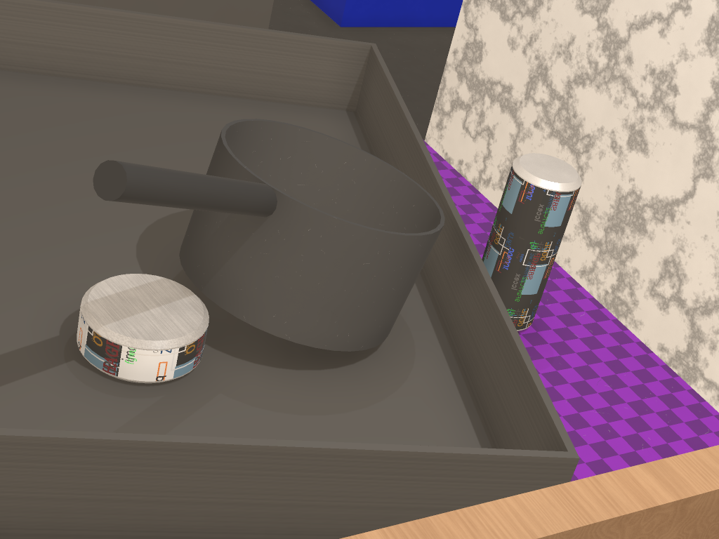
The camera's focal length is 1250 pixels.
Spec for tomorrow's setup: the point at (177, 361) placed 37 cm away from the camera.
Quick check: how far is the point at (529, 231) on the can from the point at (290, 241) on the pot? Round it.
20 cm or so.
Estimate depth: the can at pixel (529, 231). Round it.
I'd estimate 92 cm.
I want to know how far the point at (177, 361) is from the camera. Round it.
The depth is 82 cm.
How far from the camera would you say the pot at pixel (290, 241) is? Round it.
The pot at pixel (290, 241) sits about 82 cm away.
